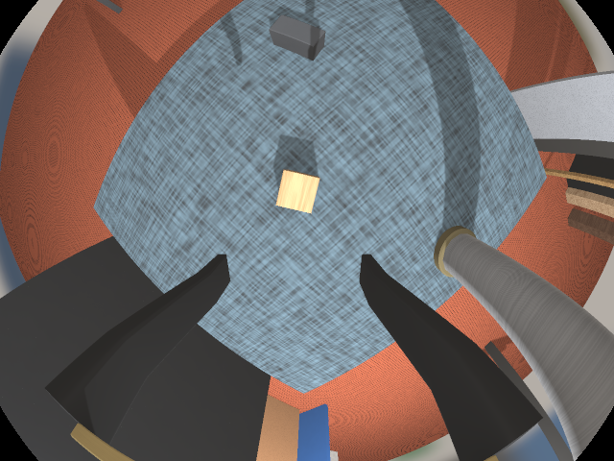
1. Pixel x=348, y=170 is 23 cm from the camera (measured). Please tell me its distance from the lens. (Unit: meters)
0.23 meters, going by the figure you gave.
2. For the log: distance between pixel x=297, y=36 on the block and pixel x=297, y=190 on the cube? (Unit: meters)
Straight line: 0.16 meters.
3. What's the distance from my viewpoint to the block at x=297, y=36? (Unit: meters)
Depth: 0.158 meters.
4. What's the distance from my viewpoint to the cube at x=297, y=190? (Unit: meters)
0.203 meters from the camera.
